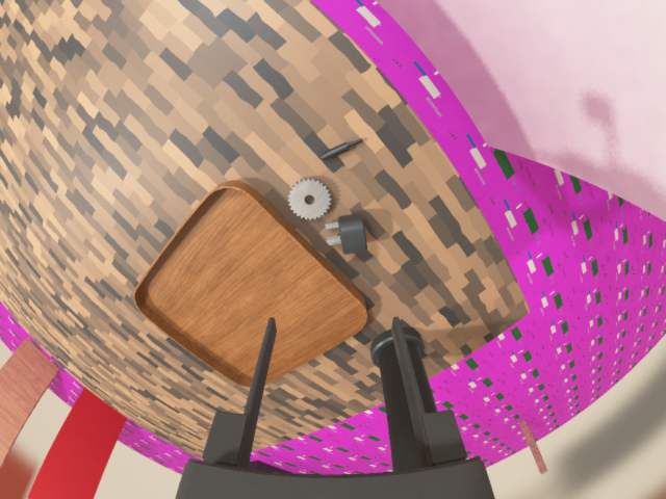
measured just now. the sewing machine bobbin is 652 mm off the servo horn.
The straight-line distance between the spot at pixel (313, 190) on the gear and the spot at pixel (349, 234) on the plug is 64 mm.
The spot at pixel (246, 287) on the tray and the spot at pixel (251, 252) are 59 mm apart.
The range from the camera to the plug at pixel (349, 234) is 316 mm.
